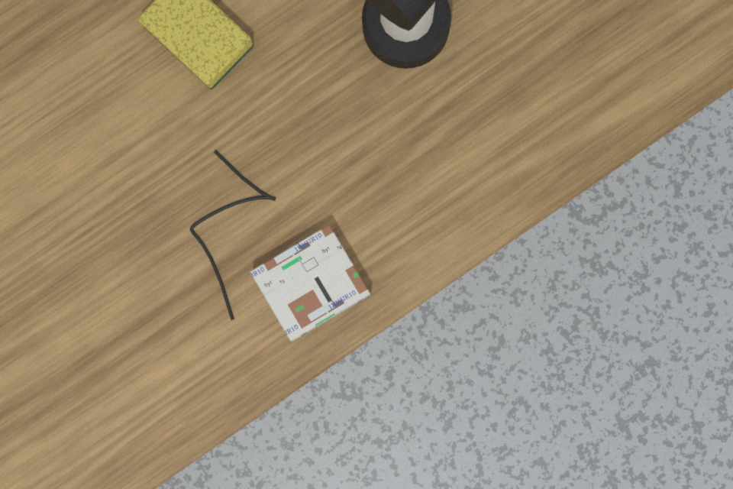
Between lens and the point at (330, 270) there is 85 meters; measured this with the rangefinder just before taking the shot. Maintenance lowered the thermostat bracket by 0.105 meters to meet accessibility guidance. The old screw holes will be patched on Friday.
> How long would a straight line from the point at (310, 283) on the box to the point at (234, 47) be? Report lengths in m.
0.228 meters or so.
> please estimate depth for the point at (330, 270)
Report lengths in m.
That 85 meters doesn't fit this picture. I'd estimate 1.007 meters.
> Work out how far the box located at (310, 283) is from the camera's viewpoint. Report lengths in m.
The camera is 1.007 meters from the box located at (310, 283).
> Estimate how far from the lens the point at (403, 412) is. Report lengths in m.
It's roughly 1.757 meters from the lens.
